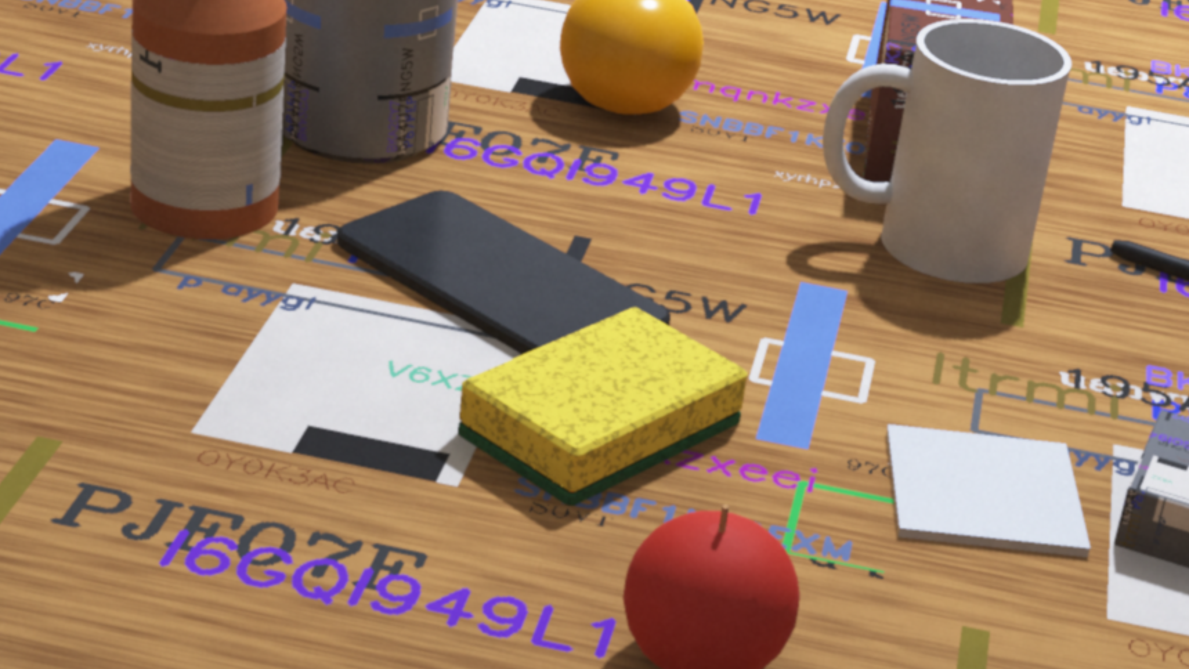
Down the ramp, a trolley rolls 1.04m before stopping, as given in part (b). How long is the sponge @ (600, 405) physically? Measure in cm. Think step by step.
Distance ≈ 97.5 cm
Edge pixels: (489, 455), (720, 356)
Size in pixels = sqrt((720 - 489)^2 + (455 - 356)^2) = 251 px
Focal length ≈ 2410 px
Actual size = distance * size in pixels / focal length = 97.5 * 251 / 2410 = 10.2 cm
